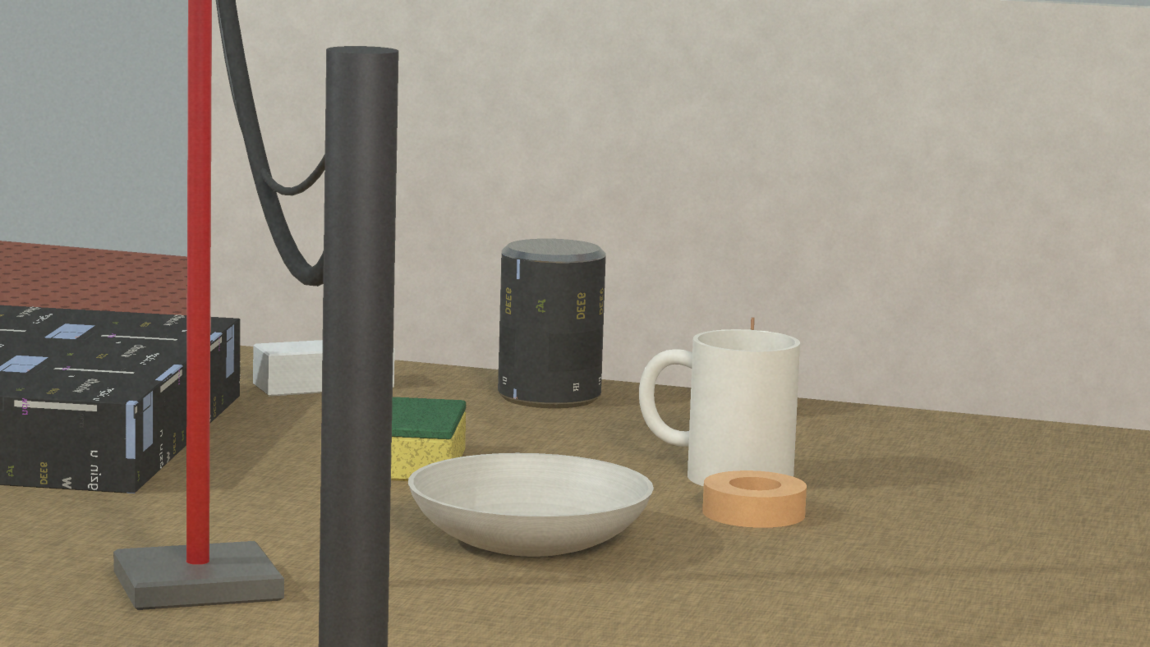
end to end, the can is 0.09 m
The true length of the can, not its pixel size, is 0.09 m.
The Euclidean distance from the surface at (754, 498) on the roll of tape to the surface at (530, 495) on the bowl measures 0.1 m.
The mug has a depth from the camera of 1.31 m.
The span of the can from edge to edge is 0.05 m.
